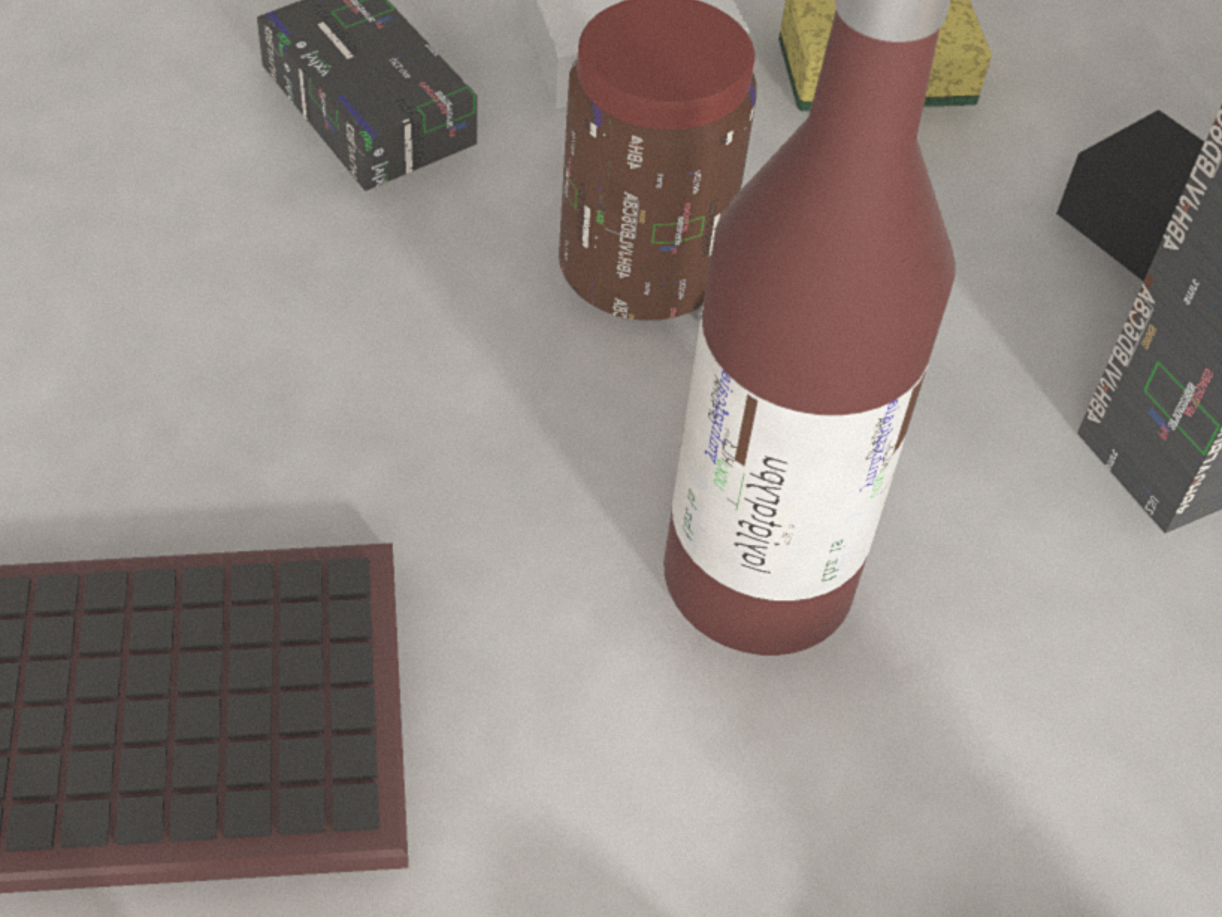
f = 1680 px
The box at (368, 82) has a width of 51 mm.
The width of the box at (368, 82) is 51 mm.
